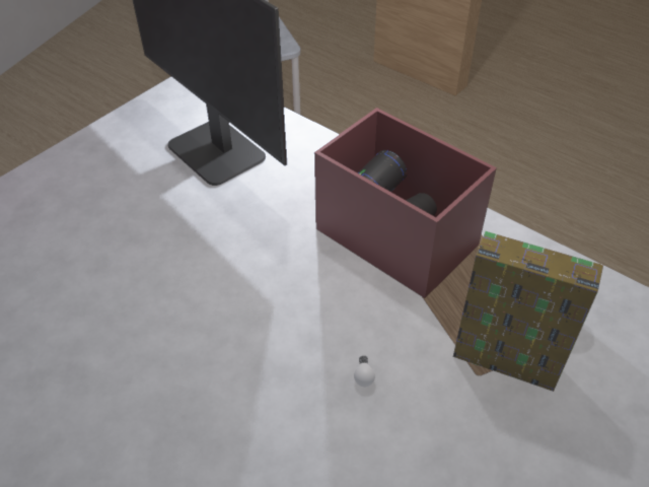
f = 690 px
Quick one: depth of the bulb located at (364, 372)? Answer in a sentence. Relative to the camera, the bulb located at (364, 372) sits at a depth of 1241 millimetres.
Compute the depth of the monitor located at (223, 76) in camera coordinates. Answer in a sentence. The depth at the monitor located at (223, 76) is 1490 millimetres.
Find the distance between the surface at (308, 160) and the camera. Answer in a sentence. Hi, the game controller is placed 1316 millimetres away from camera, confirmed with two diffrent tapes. The distance between the lens and the surface at (308, 160) is 1706 millimetres.
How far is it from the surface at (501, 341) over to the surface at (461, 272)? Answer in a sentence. Going straight from the surface at (501, 341) to the surface at (461, 272) covers 261 millimetres.
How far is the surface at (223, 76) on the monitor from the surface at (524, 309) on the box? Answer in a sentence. Measured in 3D, the distance from the surface at (223, 76) on the monitor to the surface at (524, 309) on the box is 804 millimetres.
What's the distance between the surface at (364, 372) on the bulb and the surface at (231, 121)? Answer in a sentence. Going straight from the surface at (364, 372) on the bulb to the surface at (231, 121) covers 670 millimetres.
